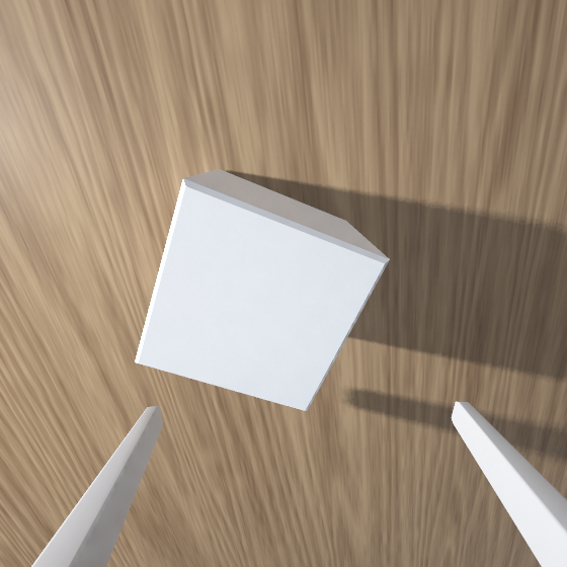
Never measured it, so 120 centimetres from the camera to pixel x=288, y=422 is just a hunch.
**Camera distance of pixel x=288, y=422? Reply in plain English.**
It's about 15.7 centimetres away.

